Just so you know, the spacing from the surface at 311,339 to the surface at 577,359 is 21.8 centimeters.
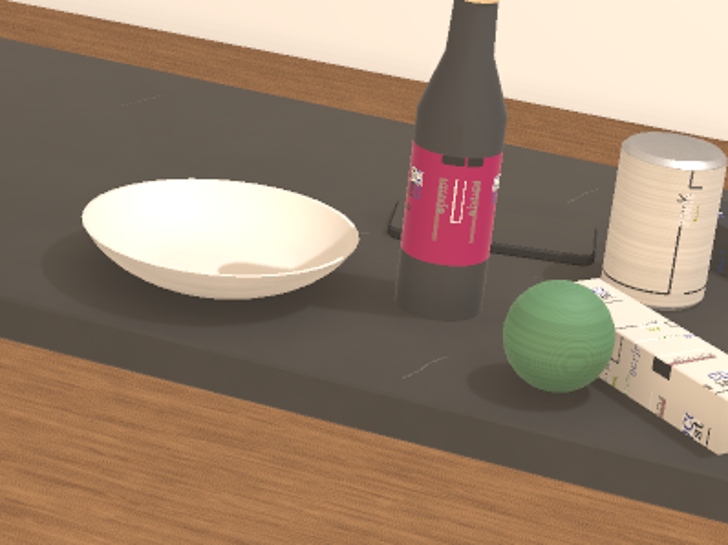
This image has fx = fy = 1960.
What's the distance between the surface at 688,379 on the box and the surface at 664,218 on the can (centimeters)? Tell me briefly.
Straight line: 23.7 centimeters.

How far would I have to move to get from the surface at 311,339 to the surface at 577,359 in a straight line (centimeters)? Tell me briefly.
Straight line: 21.8 centimeters.

